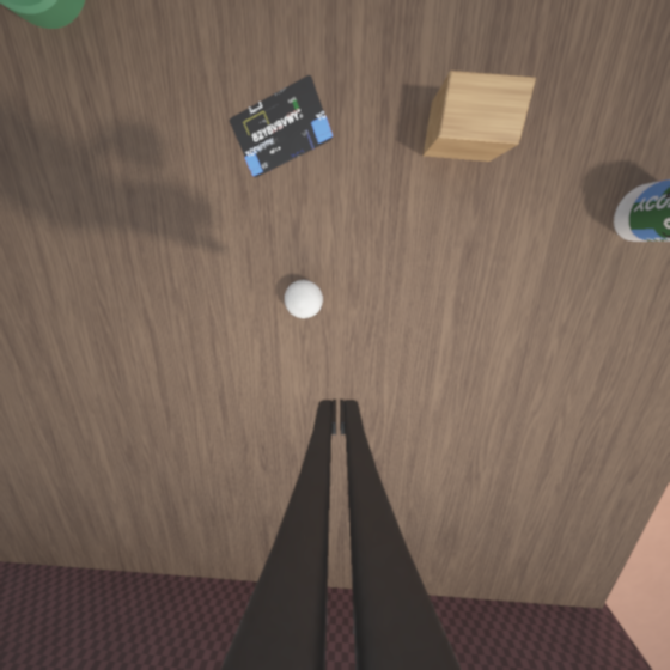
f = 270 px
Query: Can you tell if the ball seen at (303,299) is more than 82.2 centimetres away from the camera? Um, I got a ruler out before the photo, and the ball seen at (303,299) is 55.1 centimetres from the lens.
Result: No.
